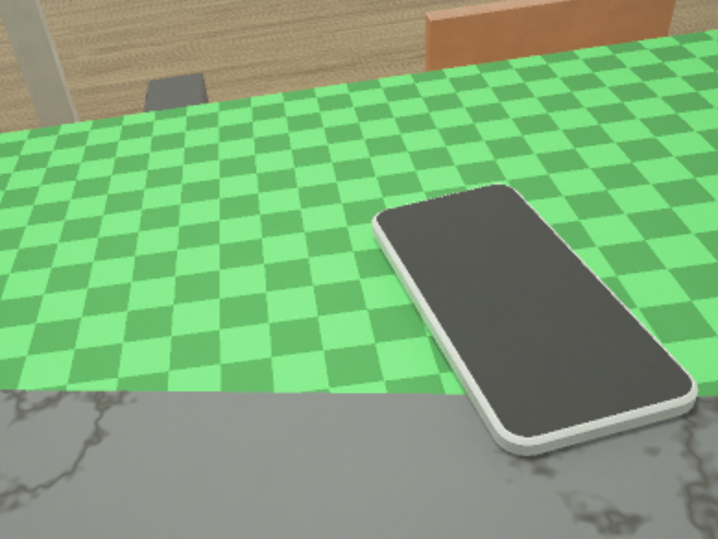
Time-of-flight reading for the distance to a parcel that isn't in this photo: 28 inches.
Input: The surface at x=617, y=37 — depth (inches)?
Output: The distance from the camera to the surface at x=617, y=37 is 65.9 inches.
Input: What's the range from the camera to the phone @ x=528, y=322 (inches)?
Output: The depth of the phone @ x=528, y=322 is 10.6 inches.
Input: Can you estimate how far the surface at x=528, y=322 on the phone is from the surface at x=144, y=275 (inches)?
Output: The straight-line distance between the surface at x=528, y=322 on the phone and the surface at x=144, y=275 is 6.5 inches.
